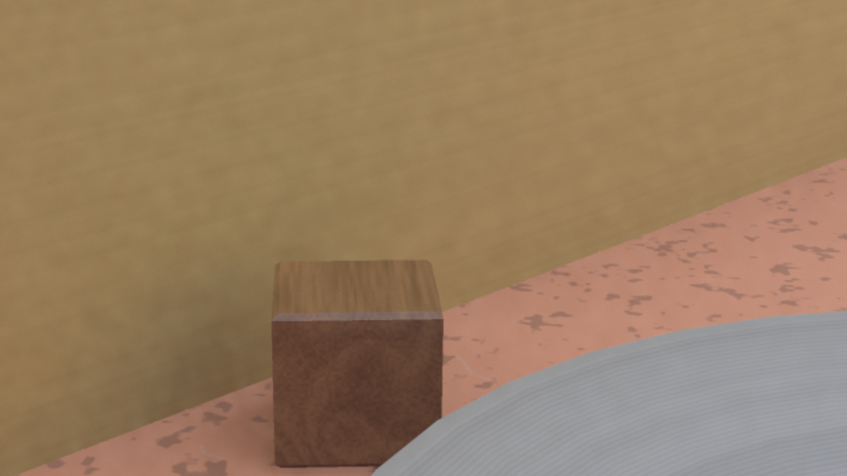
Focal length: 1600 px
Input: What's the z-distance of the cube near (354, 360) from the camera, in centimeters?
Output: It's 27.9cm away.
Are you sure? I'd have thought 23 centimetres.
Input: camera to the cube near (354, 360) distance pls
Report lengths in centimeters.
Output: It's about 27.9cm away.
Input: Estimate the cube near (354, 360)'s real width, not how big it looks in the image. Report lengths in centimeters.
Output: 3cm or so.
